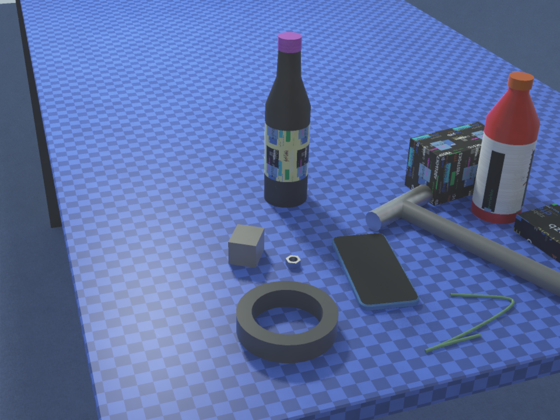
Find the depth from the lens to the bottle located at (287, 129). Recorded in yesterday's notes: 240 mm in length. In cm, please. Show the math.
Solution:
True size ~ 24.0 cm (your figure)
Opposite edges: (286, 207), (289, 32)
Size in the image = sqrt((289 - 286)**2 + (207 - 32)**2) = 175 px
Focal length ~ 770 px
Depth = focal length * true size / size in the image = 770 * 24.0 / 175 = 105.6 cm
